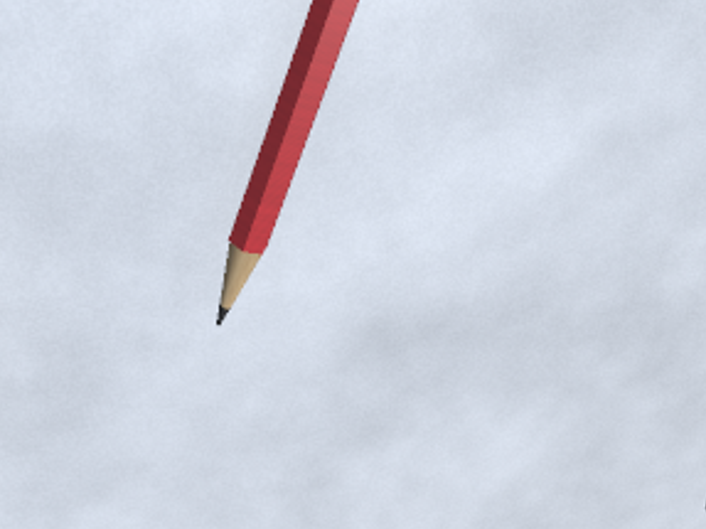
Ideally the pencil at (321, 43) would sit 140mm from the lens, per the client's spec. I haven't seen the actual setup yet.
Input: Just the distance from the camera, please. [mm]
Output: 186
